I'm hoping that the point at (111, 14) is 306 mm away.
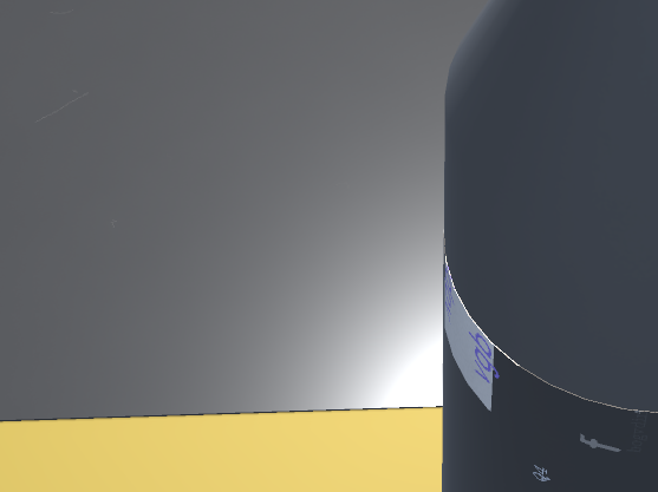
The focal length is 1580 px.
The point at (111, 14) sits 553 mm from the camera.
